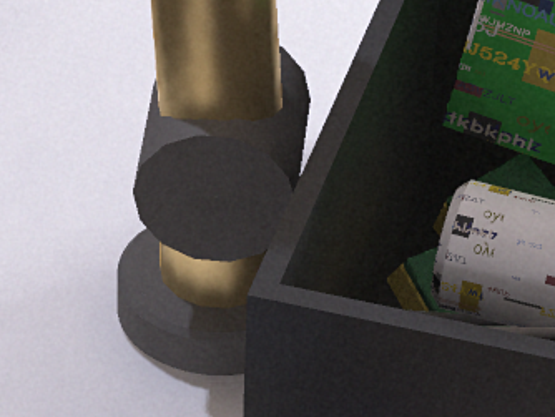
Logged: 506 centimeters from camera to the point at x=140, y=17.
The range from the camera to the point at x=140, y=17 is 506 centimeters.
